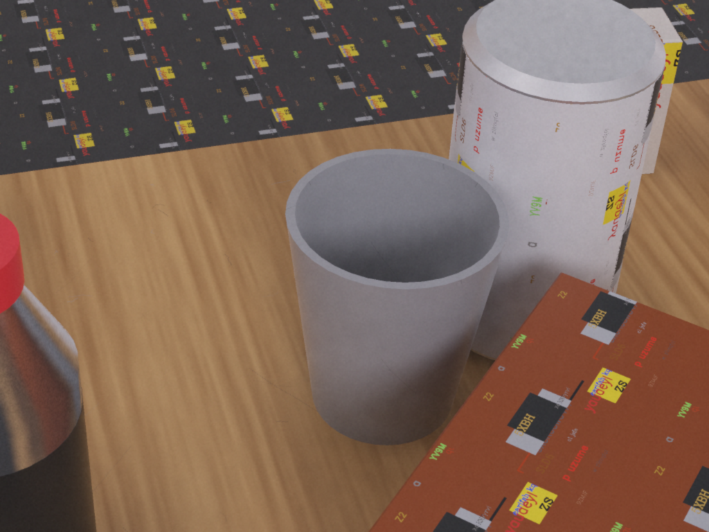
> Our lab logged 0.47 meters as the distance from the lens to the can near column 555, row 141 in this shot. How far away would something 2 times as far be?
0.94 meters
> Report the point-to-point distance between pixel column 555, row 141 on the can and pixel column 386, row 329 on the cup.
0.08 meters
